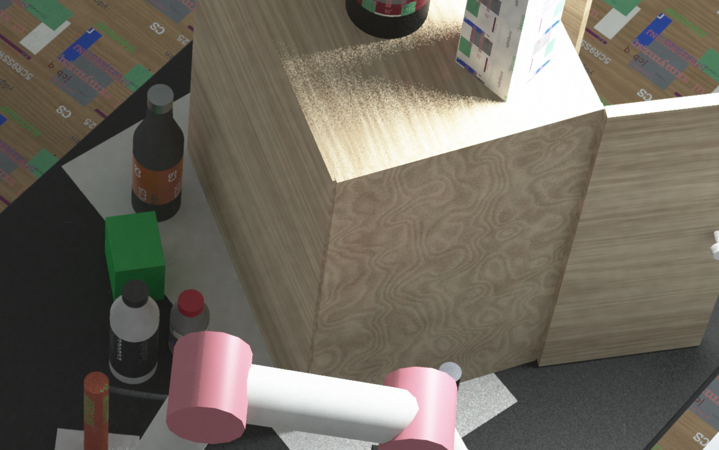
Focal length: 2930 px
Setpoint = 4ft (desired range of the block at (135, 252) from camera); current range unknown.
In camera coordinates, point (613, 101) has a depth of 16ft.
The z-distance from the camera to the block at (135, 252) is 11ft.
